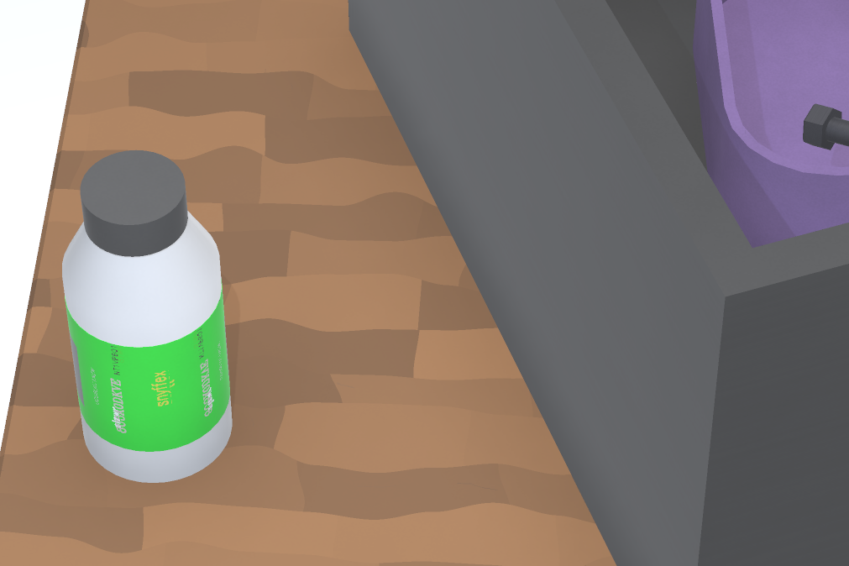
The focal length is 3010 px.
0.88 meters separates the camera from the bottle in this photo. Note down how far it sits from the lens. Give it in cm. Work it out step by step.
Depth ~ 88.0 cm (your figure)
No estimate is needed, so the answer is 88.0 cm.
